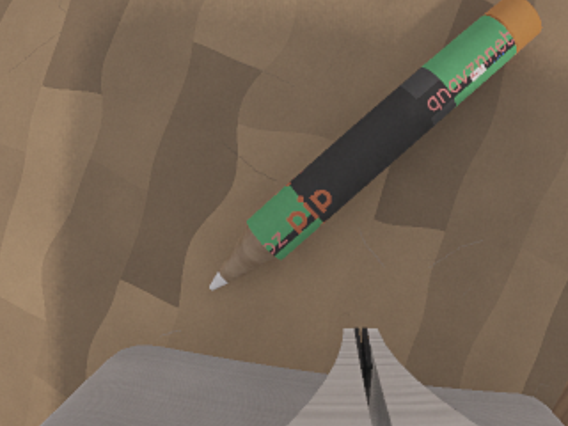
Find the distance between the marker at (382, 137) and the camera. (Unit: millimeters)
153 mm

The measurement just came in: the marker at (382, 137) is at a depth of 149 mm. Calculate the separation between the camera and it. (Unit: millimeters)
149 mm

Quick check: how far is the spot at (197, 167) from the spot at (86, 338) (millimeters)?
80 mm

